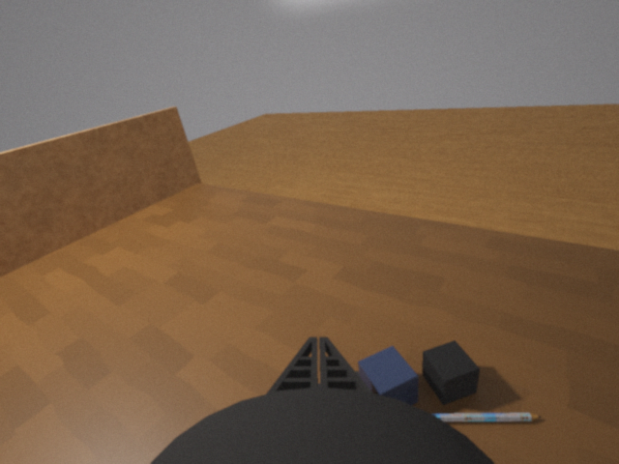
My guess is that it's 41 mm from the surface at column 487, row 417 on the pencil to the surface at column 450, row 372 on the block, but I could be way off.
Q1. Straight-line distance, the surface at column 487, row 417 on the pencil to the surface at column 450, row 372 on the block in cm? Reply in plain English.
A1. The direct distance between the surface at column 487, row 417 on the pencil and the surface at column 450, row 372 on the block works out to 5.6 cm.

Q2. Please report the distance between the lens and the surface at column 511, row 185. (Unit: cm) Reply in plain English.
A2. The distance between the lens and the surface at column 511, row 185 is 220.6 cm.

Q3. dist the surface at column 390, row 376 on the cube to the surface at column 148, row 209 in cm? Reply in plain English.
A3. From the surface at column 390, row 376 on the cube to the surface at column 148, row 209 it is 94.5 cm.

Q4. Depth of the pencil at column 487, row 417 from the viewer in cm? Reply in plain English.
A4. The camera depth at the pencil at column 487, row 417 is 35.2 cm.

